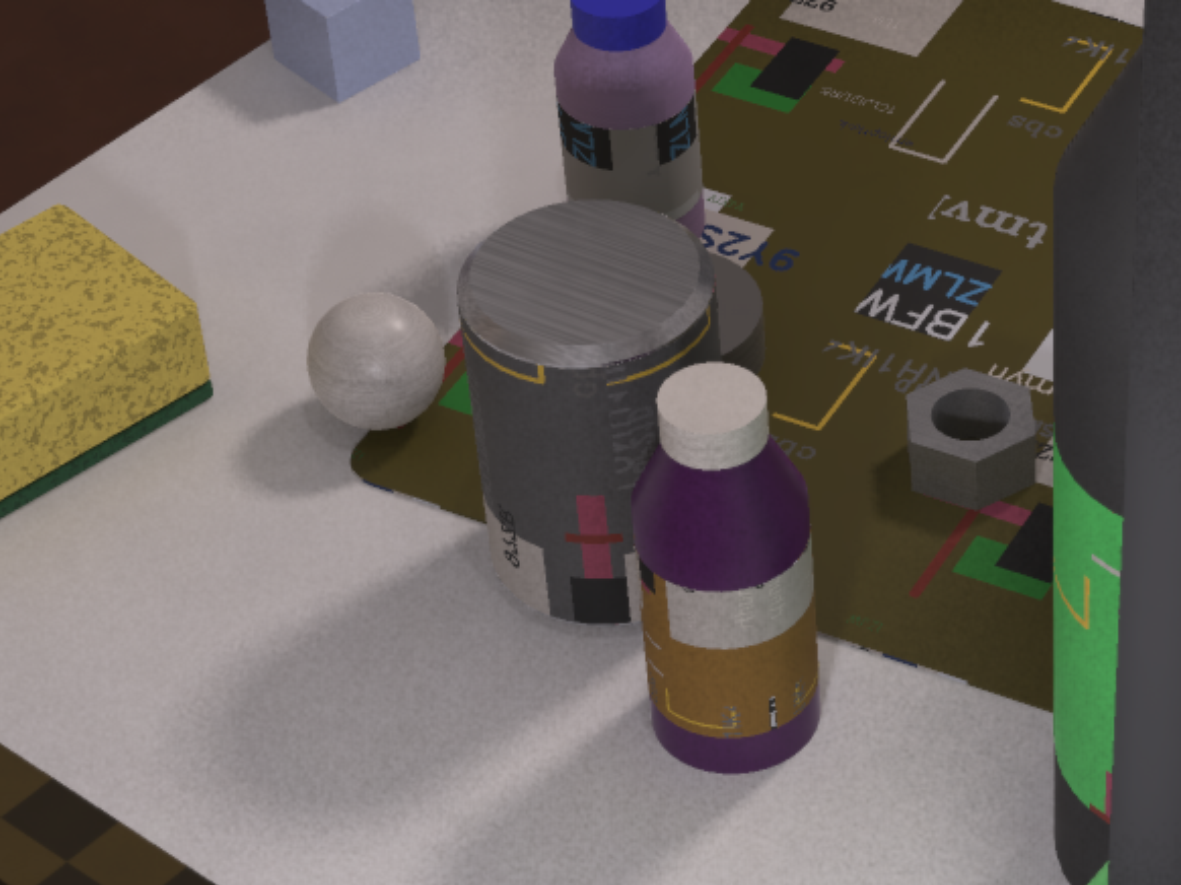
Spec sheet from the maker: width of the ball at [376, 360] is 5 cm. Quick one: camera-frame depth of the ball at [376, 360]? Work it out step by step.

Real size = 5.0 cm, as given
Edges: (314, 391), (434, 331)
Size in the image = sqrt((434 - 314)^2 + (391 - 331)^2) = 134 px
Focal length: about 4170 px
Depth = focal length * real size / size in the image = 4170 * 5.0 / 134 = 155.6 cm
